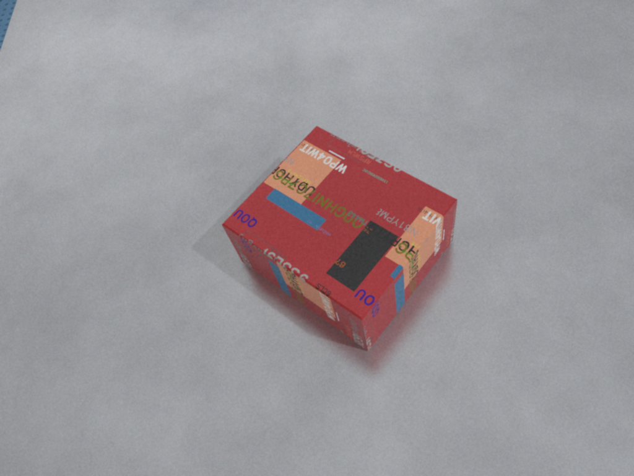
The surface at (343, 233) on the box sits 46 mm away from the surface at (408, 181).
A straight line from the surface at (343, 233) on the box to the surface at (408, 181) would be 46 mm long.
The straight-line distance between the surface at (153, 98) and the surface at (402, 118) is 189 mm.
